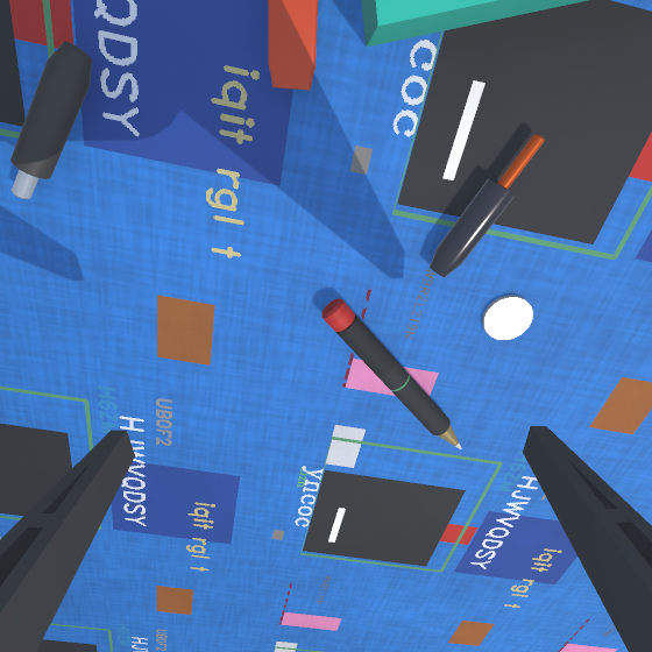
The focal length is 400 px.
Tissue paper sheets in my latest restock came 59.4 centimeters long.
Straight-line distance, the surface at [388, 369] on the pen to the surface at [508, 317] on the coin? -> The distance is about 5.2 centimeters.
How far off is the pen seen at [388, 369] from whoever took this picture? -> Roughly 16.2 centimeters.
